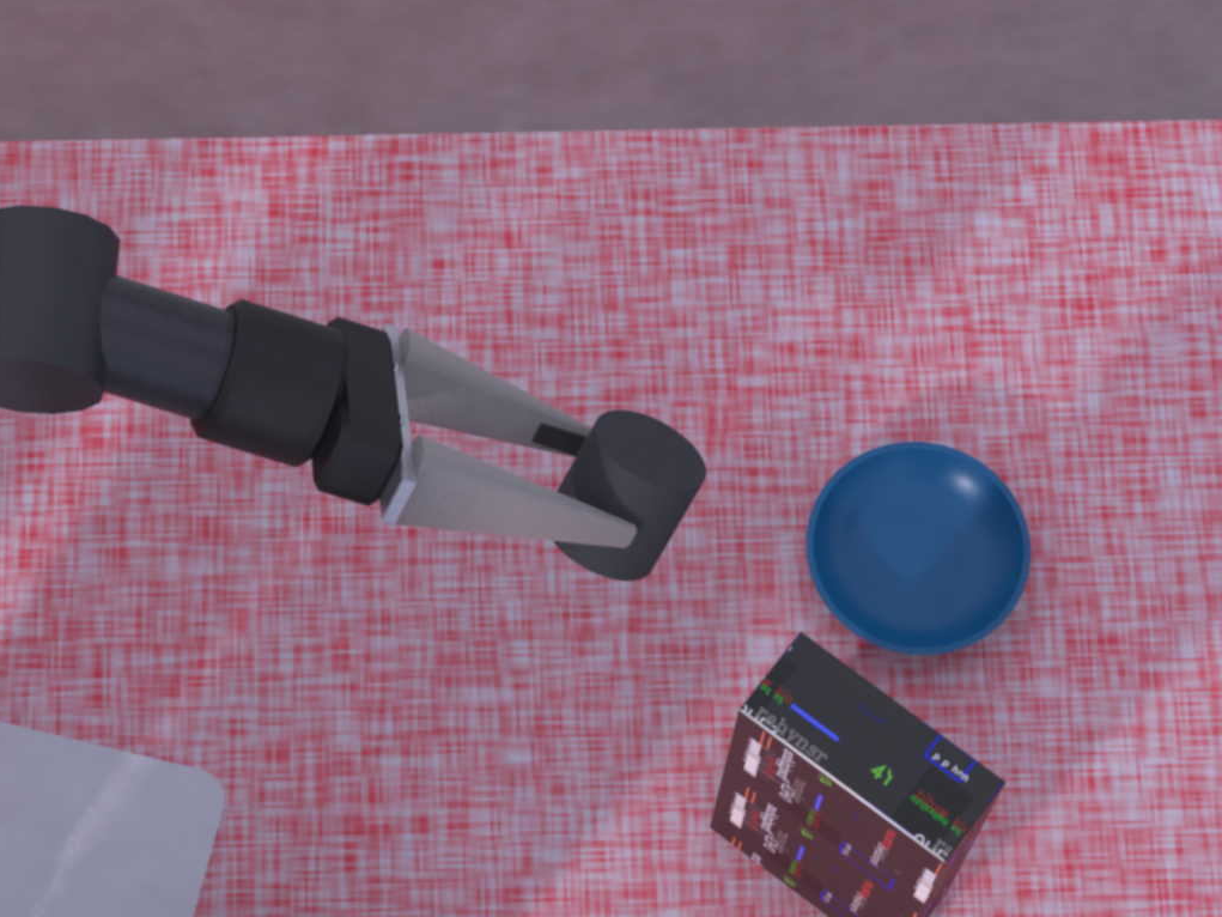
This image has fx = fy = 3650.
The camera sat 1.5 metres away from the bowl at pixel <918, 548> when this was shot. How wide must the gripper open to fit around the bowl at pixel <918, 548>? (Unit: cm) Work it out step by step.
Depth = 150.0 cm, as given
Edges: (806, 548), (1029, 548)
Apparent size = 1029 - 806 = 223 px
Real size = depth × apparent size / focal length = 150.0 × 223 / 3650 = 9.2 cm
